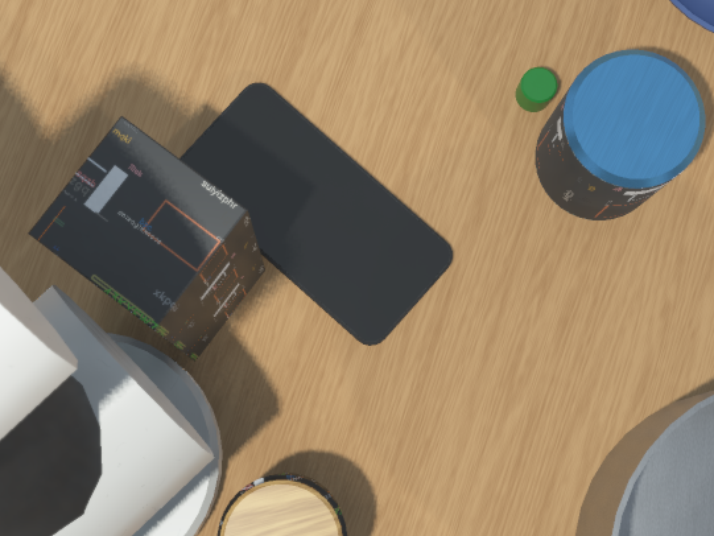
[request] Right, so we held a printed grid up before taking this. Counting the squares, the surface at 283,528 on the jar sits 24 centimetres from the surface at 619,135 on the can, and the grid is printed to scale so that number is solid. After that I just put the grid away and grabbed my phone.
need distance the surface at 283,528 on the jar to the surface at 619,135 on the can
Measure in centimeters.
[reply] 24 centimetres
